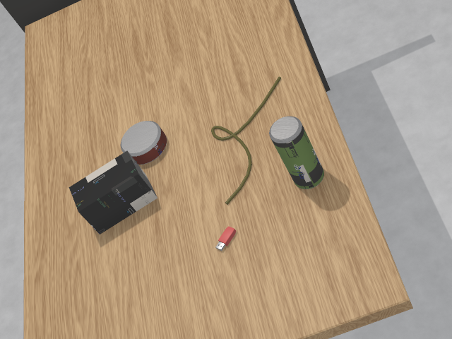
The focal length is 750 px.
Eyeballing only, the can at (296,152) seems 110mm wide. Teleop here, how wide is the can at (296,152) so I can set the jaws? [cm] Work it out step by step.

Depth ≈ 118.1 cm
Edges: (282, 160), (312, 145)
Size in the image = √((312 − 282)² + (160 − 145)²) = 34 px
Real size = depth × size in the image ÷ focal length = 118.1 × 34 ÷ 750 = 5.4 cm
